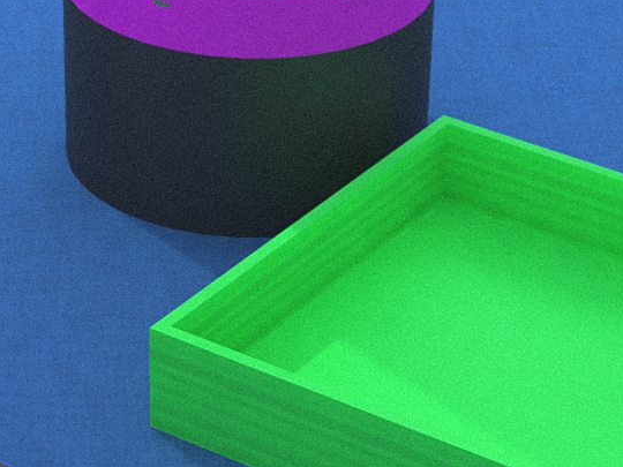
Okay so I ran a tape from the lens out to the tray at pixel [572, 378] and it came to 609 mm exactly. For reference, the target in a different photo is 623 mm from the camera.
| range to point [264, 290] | 613 mm |
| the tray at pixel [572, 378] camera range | 609 mm |
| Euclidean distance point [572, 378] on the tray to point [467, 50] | 171 mm |
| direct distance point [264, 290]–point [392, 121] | 75 mm |
